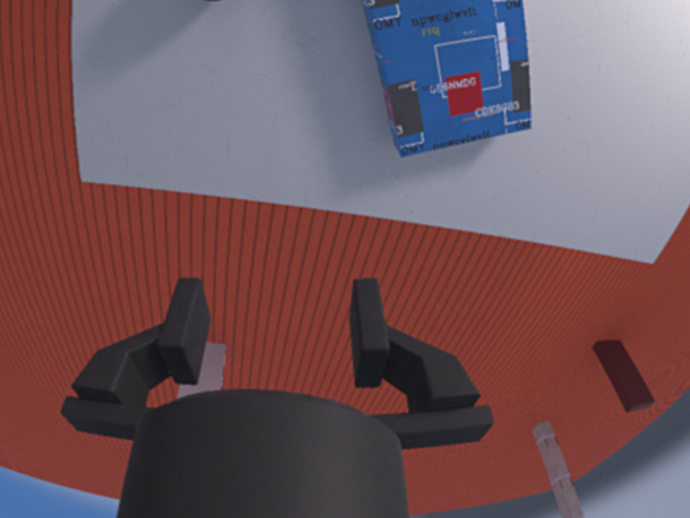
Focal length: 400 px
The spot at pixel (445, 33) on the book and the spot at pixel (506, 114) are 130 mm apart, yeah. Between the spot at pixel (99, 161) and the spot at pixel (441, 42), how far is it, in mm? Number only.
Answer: 465
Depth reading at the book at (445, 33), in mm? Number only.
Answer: 384
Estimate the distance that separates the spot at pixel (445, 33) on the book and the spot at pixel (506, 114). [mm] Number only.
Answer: 130
